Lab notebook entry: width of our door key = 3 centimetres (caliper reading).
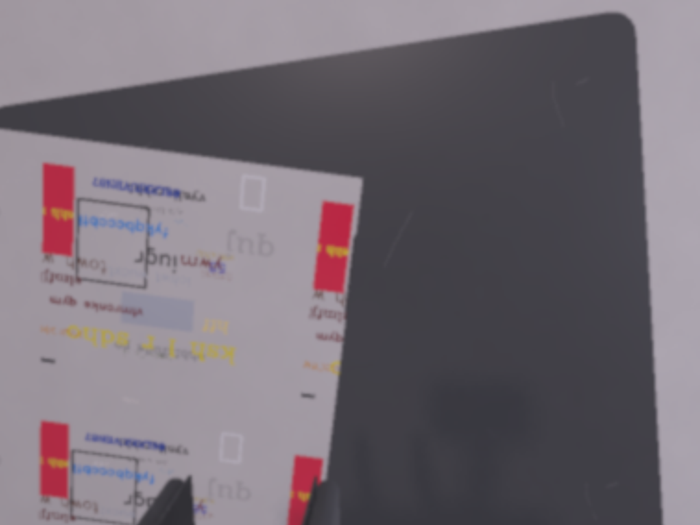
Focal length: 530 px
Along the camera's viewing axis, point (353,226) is 27 centimetres out.
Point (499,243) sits 27 centimetres from the camera.
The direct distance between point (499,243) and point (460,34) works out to 10 centimetres.
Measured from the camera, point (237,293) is 28 centimetres away.
